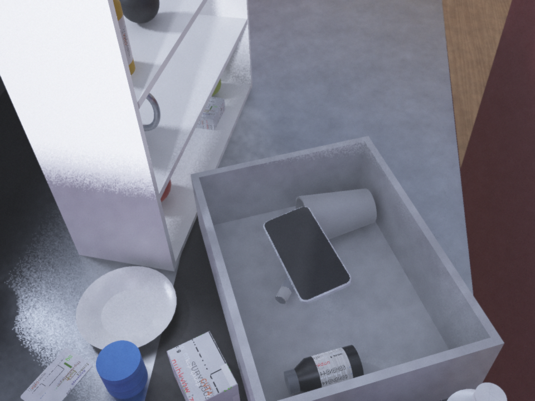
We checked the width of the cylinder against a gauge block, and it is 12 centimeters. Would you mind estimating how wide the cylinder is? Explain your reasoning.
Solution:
Actual span = 12.0 cm (as stated)
So the width is 12.0 cm.
